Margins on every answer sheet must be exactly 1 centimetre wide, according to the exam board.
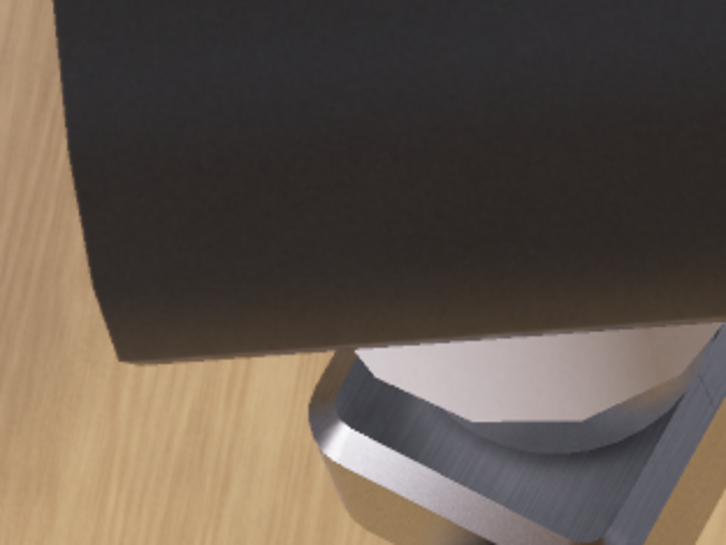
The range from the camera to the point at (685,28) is 58.1 centimetres.
